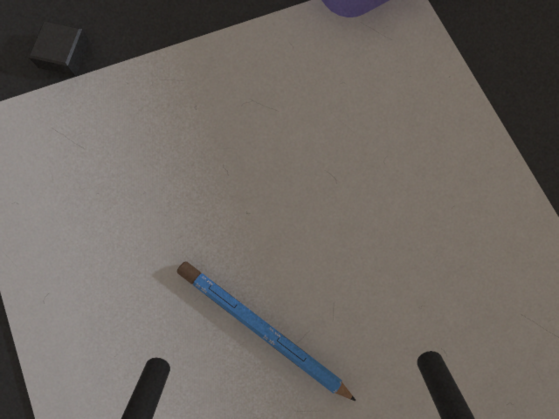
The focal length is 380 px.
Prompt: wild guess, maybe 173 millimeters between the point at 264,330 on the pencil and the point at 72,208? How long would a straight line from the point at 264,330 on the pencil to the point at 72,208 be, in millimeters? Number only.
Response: 143

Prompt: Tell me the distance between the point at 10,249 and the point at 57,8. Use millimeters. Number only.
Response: 177

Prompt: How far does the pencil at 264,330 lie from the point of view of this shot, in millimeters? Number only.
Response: 224

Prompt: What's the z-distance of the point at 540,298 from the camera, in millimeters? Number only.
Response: 247

